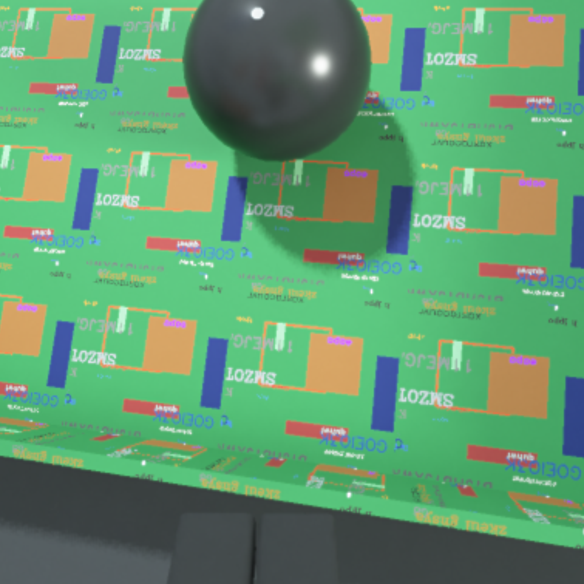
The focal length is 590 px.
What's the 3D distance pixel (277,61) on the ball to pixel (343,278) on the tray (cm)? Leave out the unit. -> 7.4
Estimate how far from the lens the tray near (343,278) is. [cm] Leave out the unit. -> 19.4
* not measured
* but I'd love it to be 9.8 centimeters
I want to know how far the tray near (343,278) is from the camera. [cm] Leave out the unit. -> 19.4
